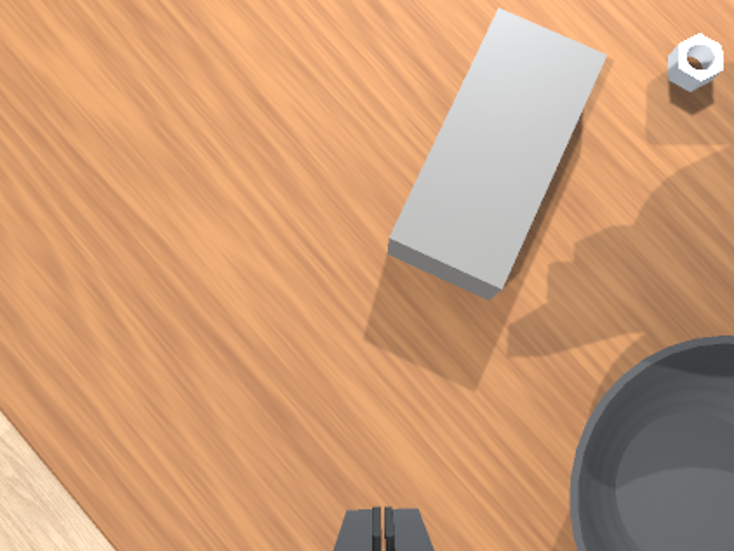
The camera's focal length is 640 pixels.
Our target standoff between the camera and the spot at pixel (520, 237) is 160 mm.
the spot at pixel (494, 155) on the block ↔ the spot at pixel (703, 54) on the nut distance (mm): 116
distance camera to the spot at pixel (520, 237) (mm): 252
